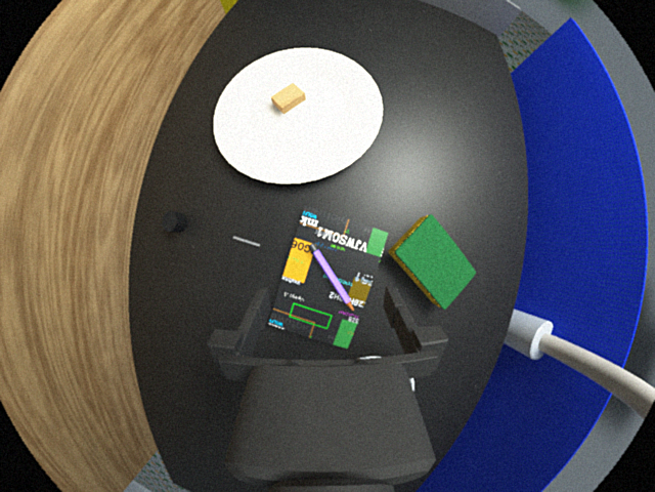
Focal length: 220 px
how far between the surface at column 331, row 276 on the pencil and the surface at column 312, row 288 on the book ~1.3 in
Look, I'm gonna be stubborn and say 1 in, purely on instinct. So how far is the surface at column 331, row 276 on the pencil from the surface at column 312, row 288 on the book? Somewhere around 1.3 in.
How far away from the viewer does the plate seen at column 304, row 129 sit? It's roughly 12 in from the lens.
